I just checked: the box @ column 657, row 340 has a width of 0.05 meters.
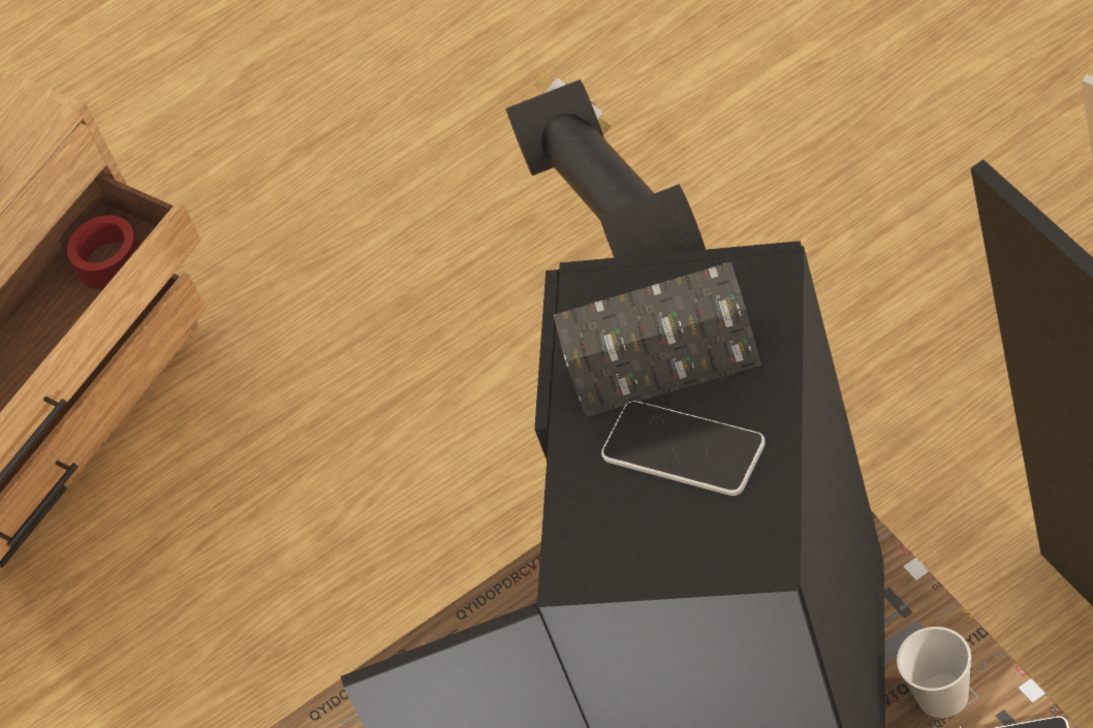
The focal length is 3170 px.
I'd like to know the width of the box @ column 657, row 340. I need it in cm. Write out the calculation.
Real span = 5.0 cm (from the question)
So the width is 5.0 cm.
